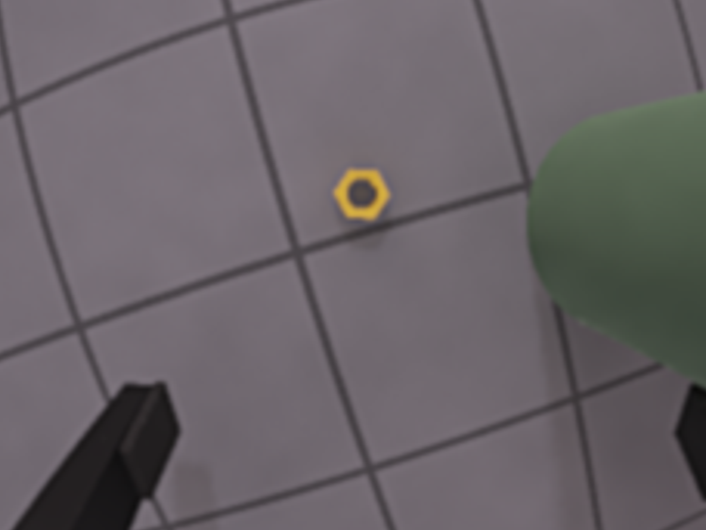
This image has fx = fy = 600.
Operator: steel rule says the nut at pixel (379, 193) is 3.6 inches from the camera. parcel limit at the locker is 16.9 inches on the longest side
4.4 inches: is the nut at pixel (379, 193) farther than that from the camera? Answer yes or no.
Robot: No
